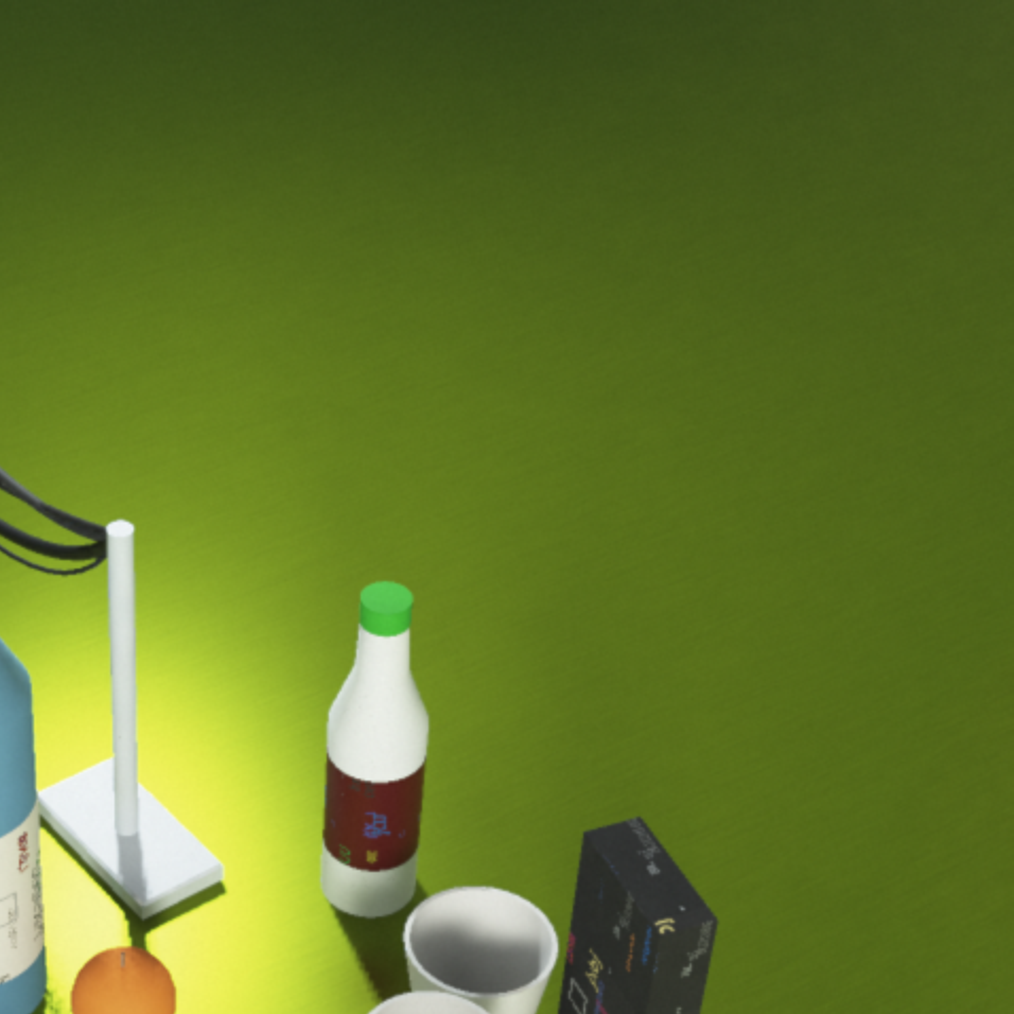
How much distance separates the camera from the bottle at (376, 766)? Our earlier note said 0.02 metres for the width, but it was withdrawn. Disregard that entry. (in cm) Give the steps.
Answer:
True size ≈ 5.8 cm
Edge pixels: (327, 746), (424, 751)
Apparent size = sqrt((424 - 327)^2 + (751 - 746)^2) = 97 px
Focal length ≈ 2410 px
Distance = focal length * true size / apparent size = 2410 * 5.8 / 97 = 144.1 cm
